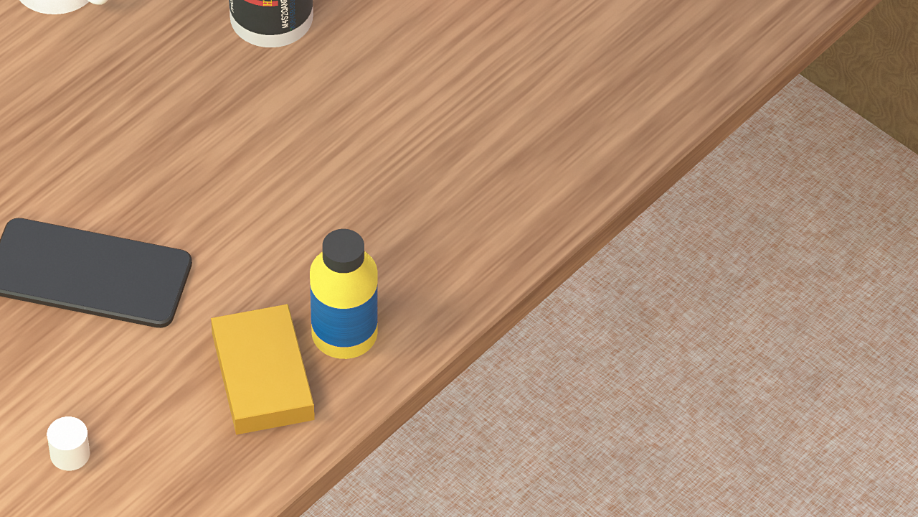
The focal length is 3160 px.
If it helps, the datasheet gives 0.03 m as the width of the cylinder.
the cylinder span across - 0.03 m
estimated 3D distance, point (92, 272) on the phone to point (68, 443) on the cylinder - 0.18 m
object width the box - 0.06 m
